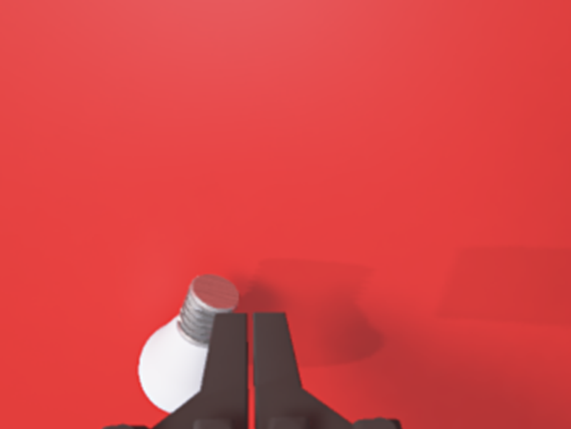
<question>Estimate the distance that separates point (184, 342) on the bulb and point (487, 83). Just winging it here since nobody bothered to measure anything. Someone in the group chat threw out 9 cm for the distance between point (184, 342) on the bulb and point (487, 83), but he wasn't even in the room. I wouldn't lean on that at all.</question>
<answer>8.6 cm</answer>
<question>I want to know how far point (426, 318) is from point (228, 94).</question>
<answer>8.1 cm</answer>
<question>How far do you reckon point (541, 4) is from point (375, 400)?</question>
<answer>11.5 cm</answer>
